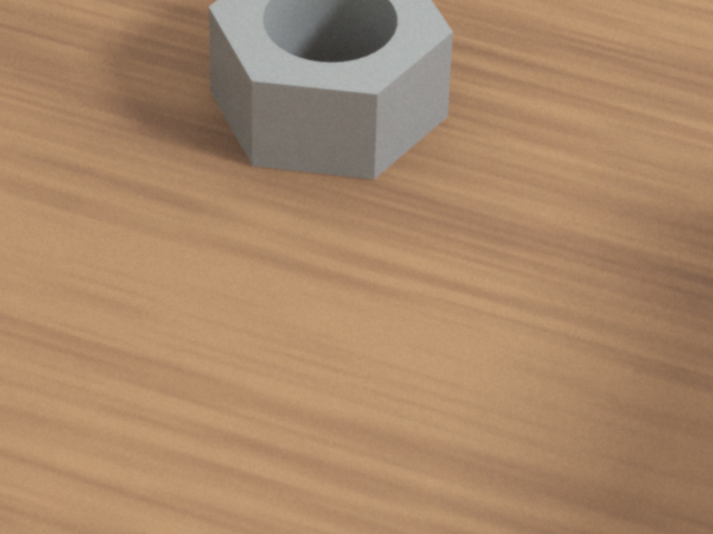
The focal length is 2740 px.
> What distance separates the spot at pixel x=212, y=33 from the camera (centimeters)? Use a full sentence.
The range from the camera to the spot at pixel x=212, y=33 is 49.7 cm.
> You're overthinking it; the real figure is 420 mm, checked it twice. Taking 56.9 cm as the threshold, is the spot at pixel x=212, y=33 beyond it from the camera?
No
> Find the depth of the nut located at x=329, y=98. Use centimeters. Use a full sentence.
The z-distance from the camera to the nut located at x=329, y=98 is 40.6 cm.
